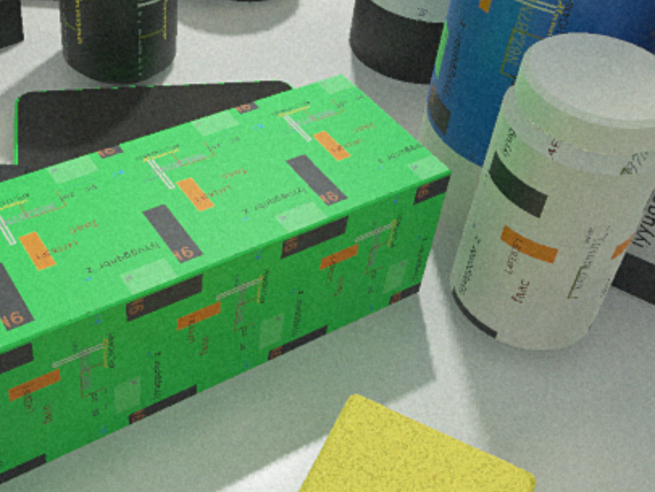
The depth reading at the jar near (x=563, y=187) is 34.3 centimetres.
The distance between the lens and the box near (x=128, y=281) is 31.4 centimetres.
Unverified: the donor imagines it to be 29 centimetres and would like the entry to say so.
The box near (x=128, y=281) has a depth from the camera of 31.4 centimetres.
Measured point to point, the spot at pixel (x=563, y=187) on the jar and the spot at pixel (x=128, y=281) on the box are 15.3 centimetres apart.
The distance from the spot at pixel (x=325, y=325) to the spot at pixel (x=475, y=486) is 9.4 centimetres.
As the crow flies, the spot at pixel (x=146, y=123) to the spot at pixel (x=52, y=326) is 19.3 centimetres.
